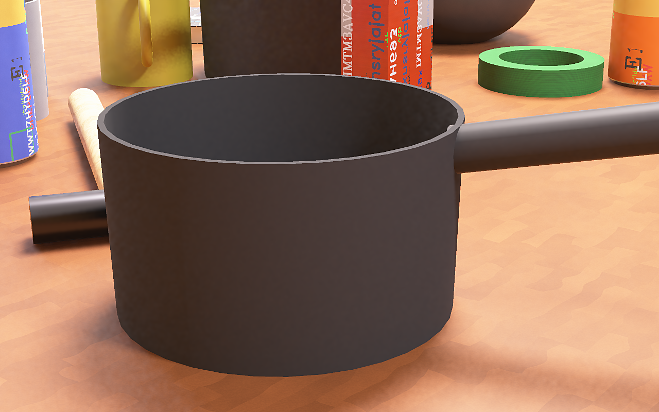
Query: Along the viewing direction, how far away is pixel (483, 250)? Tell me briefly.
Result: Depth: 59.8 centimeters.
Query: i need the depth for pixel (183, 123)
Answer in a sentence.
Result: I'd say 57.1 centimeters.
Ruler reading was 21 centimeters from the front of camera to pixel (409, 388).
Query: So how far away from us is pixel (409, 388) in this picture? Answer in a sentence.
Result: I'll go with the given 21 centimeters.
